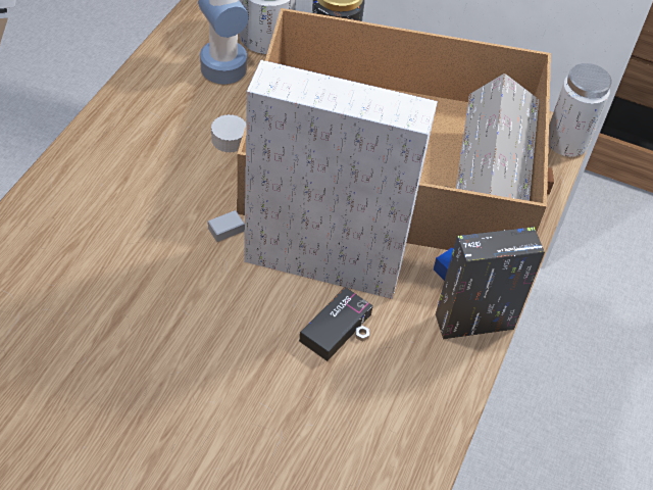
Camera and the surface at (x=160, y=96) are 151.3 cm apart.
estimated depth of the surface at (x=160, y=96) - 151.3 cm
